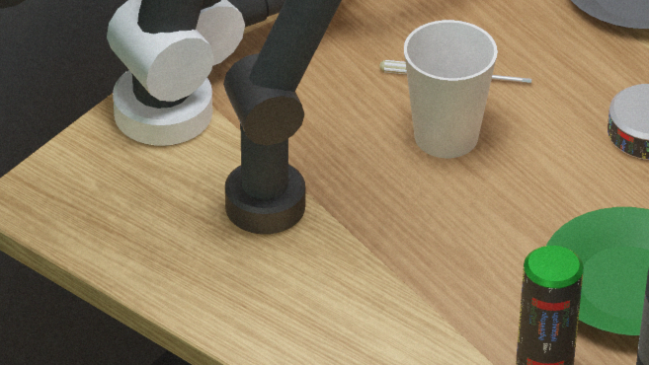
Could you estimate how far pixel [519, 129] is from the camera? roughly 259 cm
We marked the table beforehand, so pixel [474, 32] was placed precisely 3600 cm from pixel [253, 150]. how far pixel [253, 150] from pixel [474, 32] It looks closer to 27 cm, so I'd double-check that 3600 cm.
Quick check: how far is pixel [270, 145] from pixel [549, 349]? roughly 34 cm
